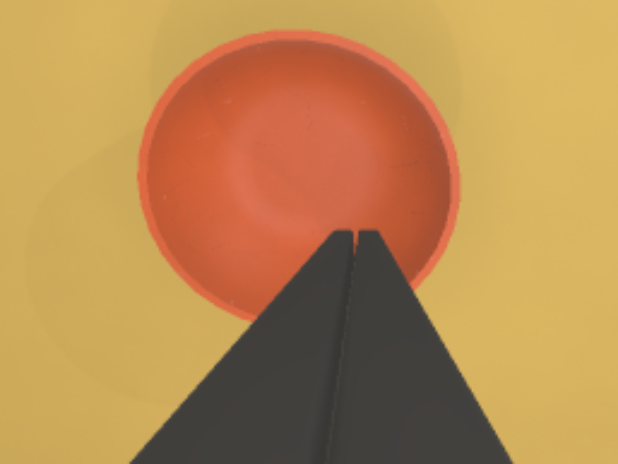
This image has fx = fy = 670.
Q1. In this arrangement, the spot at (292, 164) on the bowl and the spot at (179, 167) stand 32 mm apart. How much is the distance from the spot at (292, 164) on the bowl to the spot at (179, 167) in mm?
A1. 32 mm.

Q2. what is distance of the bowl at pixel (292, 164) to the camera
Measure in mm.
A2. Roughly 201 mm.

